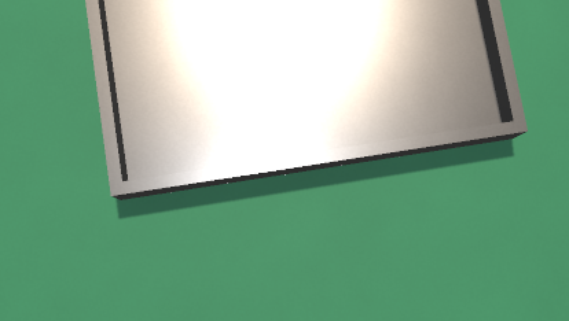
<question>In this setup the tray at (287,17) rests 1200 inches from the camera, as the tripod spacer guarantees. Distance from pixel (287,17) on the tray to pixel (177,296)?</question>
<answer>3.4 inches</answer>
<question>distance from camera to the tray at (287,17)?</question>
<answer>It looks closer to 6.9 inches, so I'd double-check that 1200 inches.</answer>
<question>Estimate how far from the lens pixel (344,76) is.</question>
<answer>6.8 inches</answer>
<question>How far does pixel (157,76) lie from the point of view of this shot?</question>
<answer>6.7 inches</answer>
